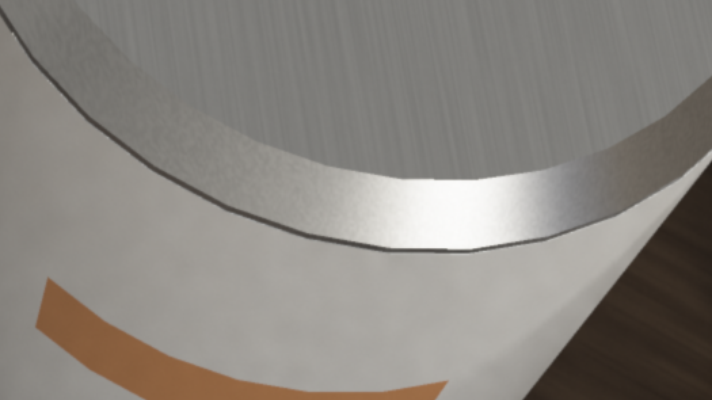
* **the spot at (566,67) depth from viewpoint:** 203 millimetres
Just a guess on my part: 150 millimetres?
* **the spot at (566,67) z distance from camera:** 203 millimetres
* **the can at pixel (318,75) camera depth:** 199 millimetres
